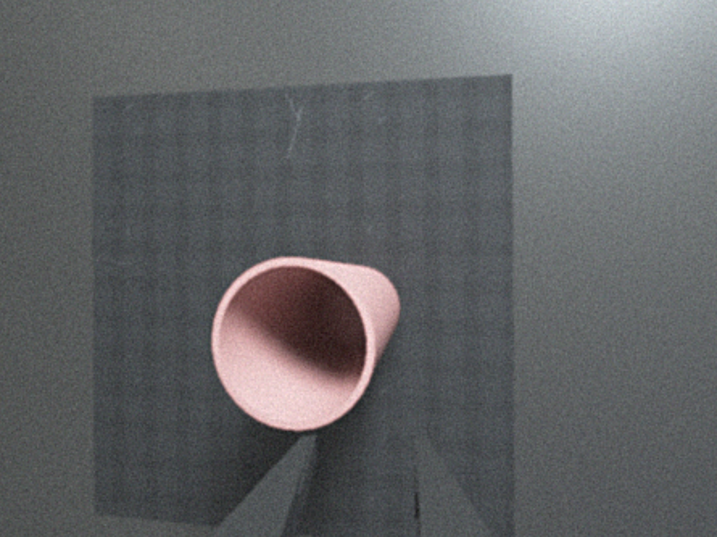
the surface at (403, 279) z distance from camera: 13 in
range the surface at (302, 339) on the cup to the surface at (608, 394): 6.7 in
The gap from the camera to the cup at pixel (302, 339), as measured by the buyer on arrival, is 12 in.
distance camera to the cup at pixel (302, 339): 12 in
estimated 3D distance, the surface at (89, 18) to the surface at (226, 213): 6.2 in
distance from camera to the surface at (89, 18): 14.4 in
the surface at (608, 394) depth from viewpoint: 11.7 in
